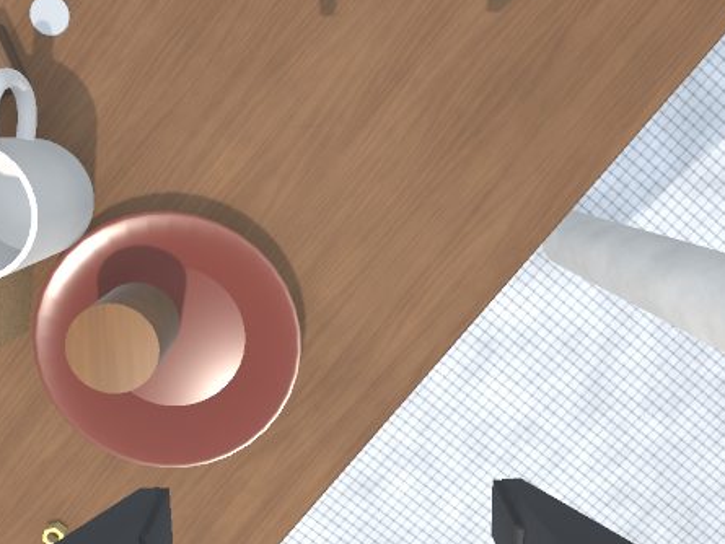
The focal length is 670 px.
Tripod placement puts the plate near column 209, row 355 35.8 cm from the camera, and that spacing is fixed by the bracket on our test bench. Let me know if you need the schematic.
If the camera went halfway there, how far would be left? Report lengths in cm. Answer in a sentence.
Going by the figure you gave, it's 17.9 cm.
